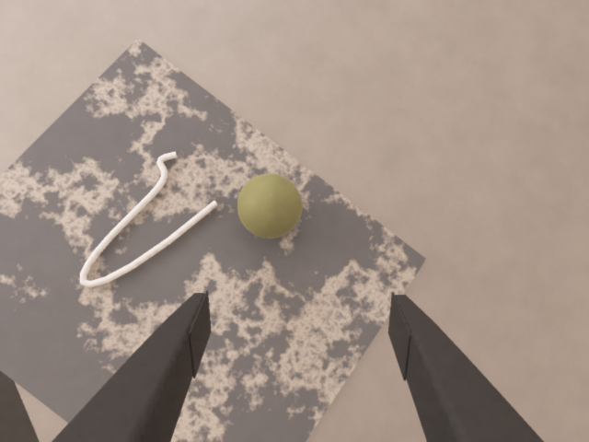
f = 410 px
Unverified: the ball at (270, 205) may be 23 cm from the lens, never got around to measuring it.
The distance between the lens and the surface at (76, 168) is 44 cm.
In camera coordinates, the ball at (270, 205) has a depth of 39 cm.
